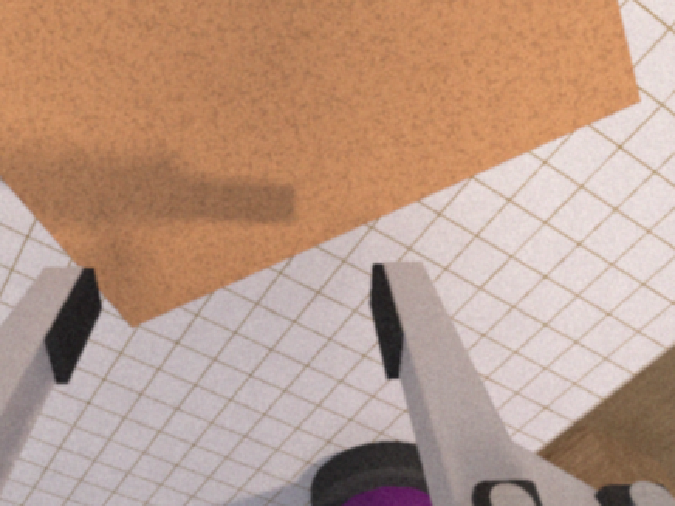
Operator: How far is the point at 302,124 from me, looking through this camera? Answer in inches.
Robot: About 4.9 inches from the camera.
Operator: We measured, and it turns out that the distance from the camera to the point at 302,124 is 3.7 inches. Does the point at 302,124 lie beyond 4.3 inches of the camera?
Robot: No
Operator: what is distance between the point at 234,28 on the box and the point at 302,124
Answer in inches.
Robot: 0.8 inches
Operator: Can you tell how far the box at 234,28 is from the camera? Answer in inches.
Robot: Depth: 3.3 inches.
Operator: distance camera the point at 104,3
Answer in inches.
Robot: The camera is 3.2 inches from the point at 104,3.
